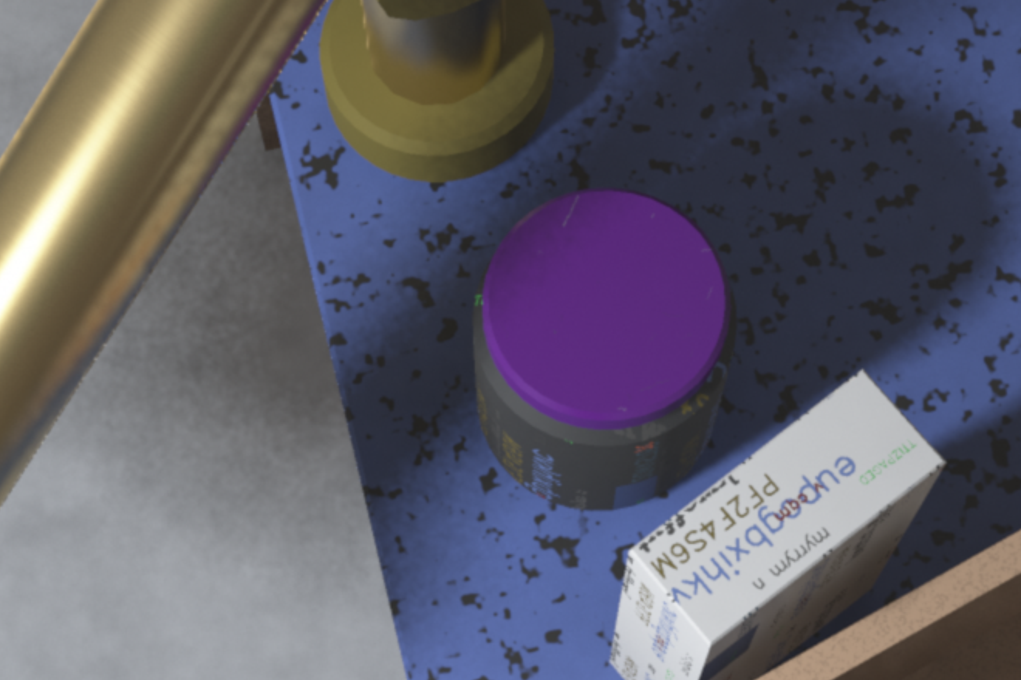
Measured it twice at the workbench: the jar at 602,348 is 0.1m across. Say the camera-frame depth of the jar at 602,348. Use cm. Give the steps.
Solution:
True size ≈ 10.0 cm (from the question)
Opposite edges: (474, 349), (732, 349)
Size in the image = 732 − 474 = 258 px
Focal length ≈ 2610 px
Depth = focal length × true size / size in the image = 2610 × 10.0 / 258 = 101.2 cm
